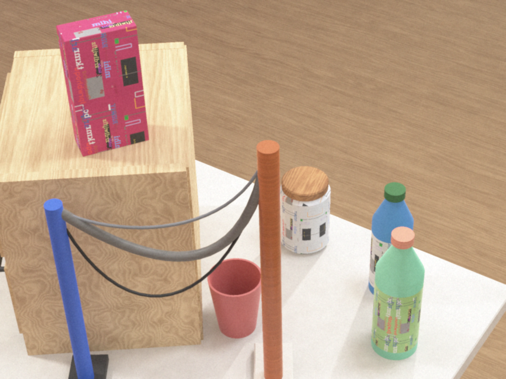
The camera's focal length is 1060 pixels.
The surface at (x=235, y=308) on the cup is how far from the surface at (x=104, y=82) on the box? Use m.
0.38
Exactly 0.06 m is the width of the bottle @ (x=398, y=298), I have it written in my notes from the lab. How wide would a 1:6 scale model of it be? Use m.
0.01
